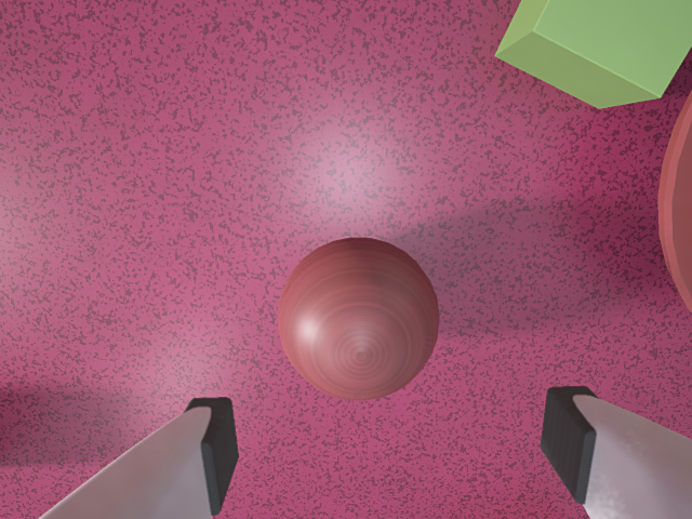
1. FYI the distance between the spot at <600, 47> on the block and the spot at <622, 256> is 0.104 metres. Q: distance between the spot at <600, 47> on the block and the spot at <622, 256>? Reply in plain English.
Straight line: 0.104 metres.
